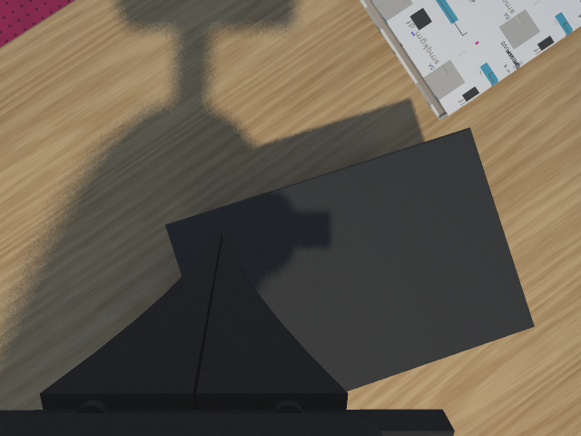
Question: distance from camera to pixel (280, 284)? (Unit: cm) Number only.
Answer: 18.9

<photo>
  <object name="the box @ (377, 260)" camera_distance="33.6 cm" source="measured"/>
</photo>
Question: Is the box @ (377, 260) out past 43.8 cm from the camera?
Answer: No

